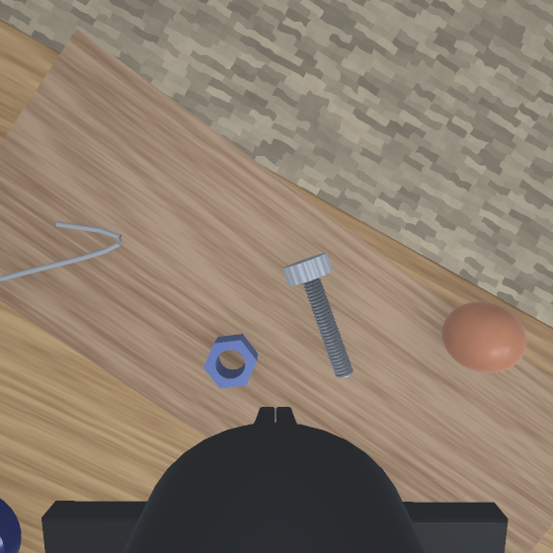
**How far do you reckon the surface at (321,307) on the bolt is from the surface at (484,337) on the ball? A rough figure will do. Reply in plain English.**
They're about 12 centimeters apart.

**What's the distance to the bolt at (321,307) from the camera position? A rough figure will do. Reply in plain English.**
That's 24 centimeters.

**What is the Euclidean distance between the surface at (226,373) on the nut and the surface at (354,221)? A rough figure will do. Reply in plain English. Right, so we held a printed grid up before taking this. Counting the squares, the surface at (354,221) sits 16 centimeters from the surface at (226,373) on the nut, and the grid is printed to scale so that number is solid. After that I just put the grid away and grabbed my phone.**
16 centimeters, going by the figure you gave.

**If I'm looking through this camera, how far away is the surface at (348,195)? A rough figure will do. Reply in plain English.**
The camera is 86 centimeters from the surface at (348,195).

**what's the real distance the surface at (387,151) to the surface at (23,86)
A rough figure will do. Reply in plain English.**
It comes to 83 centimeters.

